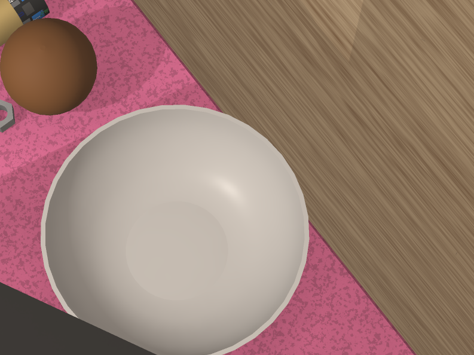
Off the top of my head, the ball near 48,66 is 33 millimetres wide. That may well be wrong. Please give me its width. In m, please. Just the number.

0.065

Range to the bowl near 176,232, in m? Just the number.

0.953

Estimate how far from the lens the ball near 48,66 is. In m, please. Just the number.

0.924

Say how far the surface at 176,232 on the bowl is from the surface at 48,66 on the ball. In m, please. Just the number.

0.142

